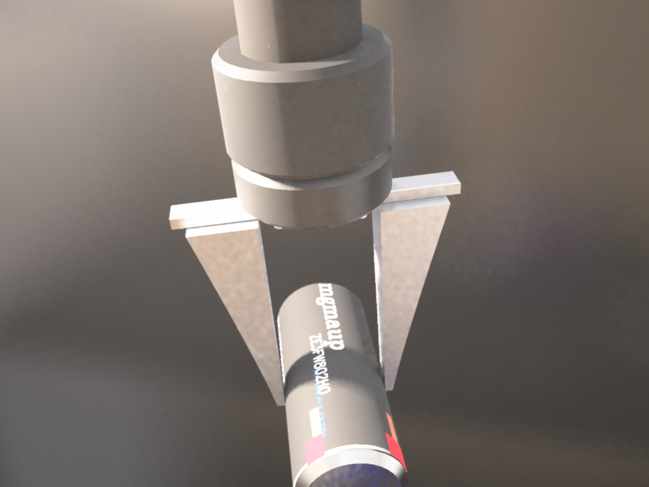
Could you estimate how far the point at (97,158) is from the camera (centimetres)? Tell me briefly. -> That's 58.5 cm.
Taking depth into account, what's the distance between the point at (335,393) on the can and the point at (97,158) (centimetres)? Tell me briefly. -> It comes to 35.2 cm.
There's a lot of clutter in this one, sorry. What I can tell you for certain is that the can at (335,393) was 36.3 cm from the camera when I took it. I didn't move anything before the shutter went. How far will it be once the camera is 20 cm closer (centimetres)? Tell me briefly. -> It works out to 16.3 cm.
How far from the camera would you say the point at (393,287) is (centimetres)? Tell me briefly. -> The camera is 35.5 cm from the point at (393,287).
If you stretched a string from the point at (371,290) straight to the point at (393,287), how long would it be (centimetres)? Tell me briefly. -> I get 28.4 cm.
